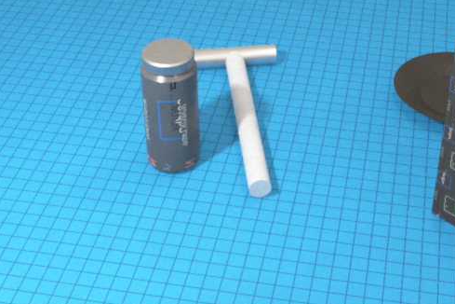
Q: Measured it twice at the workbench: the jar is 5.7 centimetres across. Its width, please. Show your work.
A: Actual size = 5.7 cm (as stated)
Answer: 5.7 cm
